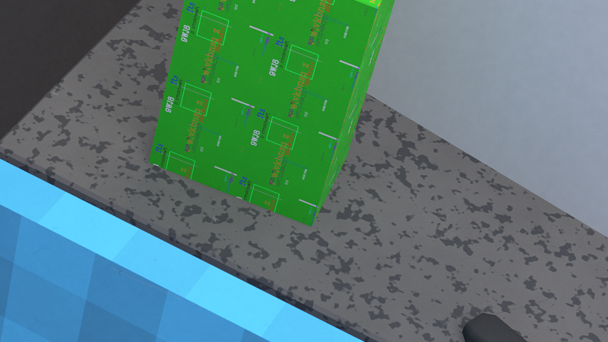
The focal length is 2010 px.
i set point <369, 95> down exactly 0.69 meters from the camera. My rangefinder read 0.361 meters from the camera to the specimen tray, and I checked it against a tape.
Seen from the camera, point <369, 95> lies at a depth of 0.69 meters.
